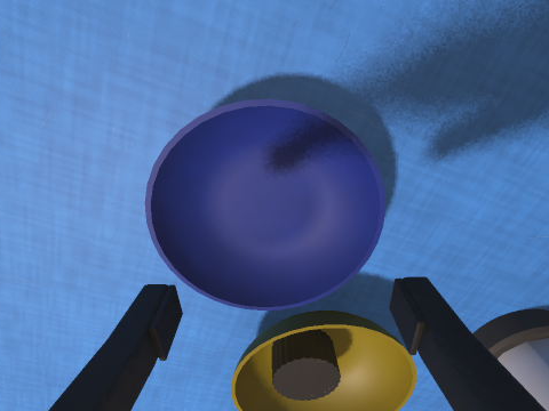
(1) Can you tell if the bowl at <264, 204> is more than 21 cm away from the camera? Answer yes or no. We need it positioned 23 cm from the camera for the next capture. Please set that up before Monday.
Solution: no
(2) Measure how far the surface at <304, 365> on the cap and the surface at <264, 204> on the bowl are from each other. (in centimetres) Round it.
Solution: 12 cm
